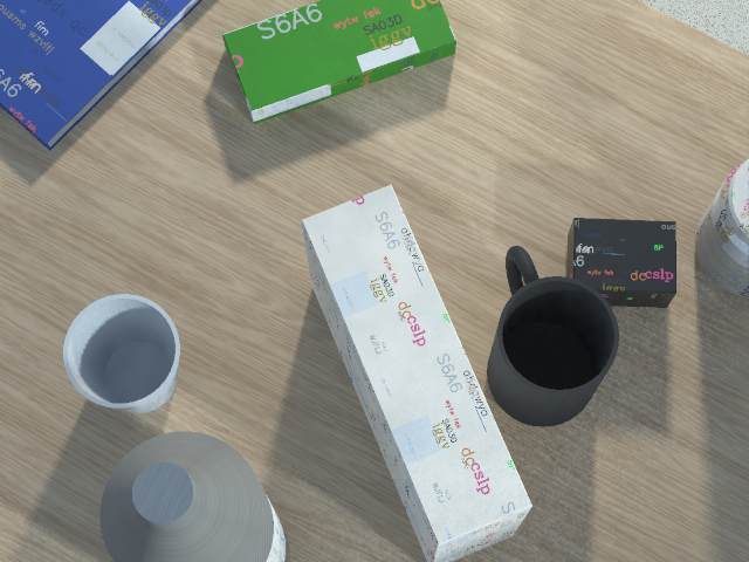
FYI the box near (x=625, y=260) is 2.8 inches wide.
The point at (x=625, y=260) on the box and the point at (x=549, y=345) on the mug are 3.1 inches apart.
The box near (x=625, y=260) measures 2.8 inches across.
